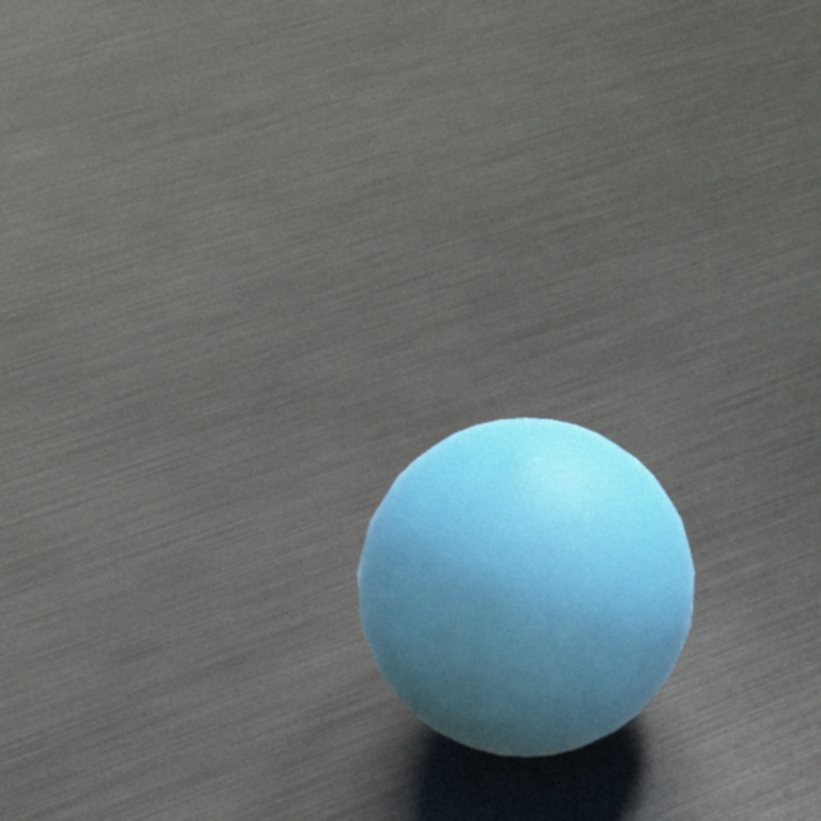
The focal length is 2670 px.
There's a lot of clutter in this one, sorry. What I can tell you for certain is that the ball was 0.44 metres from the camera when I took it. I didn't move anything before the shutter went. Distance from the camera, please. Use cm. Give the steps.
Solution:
Distance from the camera ≈ 44.0 cm (your figure)
No estimate is needed, so the answer is 44.0 cm.
